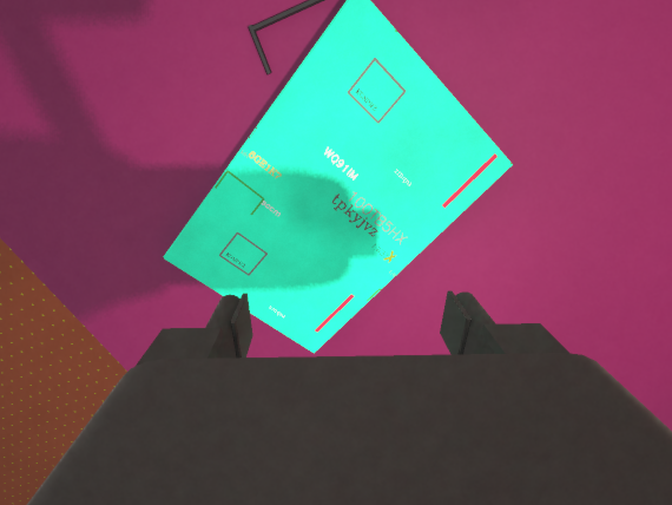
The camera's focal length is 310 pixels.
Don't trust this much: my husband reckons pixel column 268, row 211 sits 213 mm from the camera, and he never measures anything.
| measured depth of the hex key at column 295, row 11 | 172 mm. |
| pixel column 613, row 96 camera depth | 203 mm. |
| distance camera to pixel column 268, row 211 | 209 mm. |
